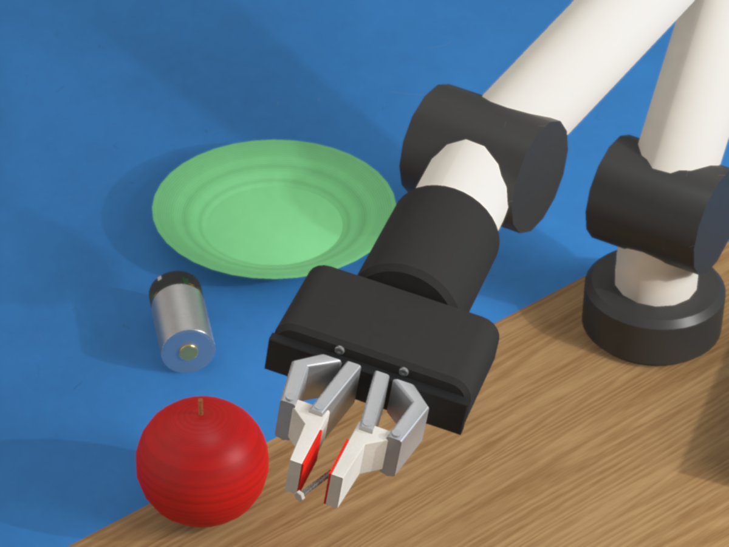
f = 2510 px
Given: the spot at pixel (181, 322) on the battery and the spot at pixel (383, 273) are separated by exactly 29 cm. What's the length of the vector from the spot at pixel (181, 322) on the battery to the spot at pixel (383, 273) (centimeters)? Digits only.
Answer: 29
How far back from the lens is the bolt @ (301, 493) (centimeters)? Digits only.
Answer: 137
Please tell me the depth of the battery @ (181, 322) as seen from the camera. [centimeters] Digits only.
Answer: 173.8
